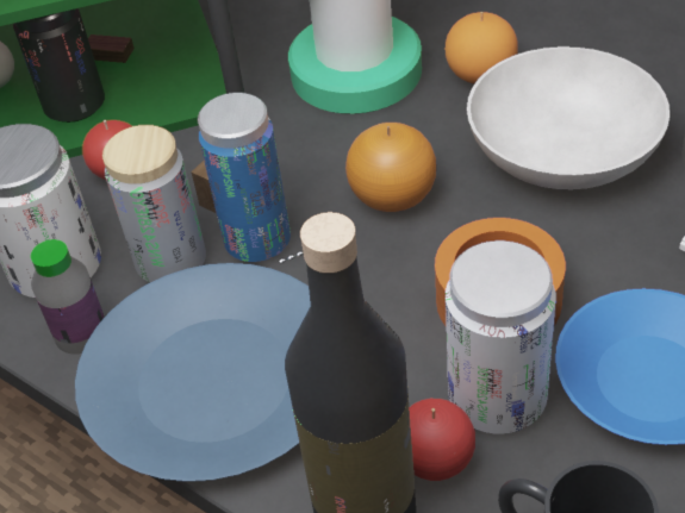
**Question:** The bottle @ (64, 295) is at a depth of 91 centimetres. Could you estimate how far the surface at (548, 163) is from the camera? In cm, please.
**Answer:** 107 centimetres

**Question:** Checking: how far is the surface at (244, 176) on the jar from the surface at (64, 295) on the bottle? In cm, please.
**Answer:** 17.7 centimetres

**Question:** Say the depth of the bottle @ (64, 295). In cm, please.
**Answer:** 91 centimetres

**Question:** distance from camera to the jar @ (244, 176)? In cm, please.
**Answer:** 93.5 centimetres

